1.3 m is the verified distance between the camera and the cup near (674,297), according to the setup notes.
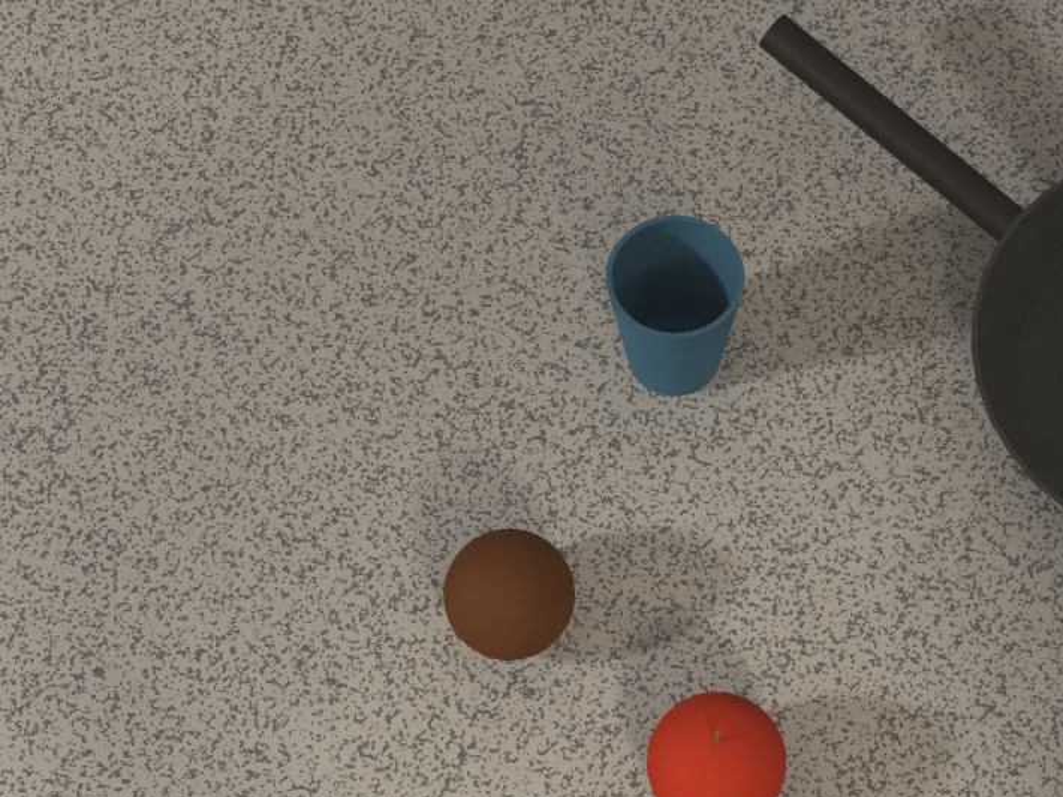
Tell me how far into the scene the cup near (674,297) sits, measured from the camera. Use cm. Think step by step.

Depth ≈ 130.0 cm (as stated)
No estimate is needed, so the answer is 130.0 cm.
